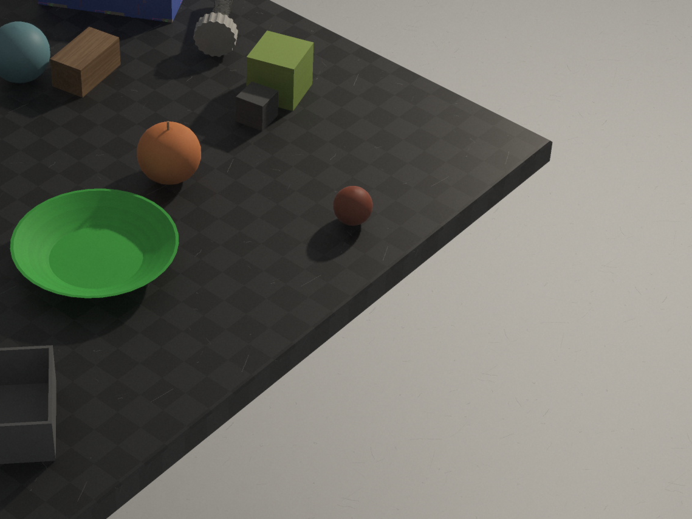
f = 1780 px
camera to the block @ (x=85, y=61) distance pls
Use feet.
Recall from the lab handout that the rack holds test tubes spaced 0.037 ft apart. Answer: I'd estimate 6.3 ft.
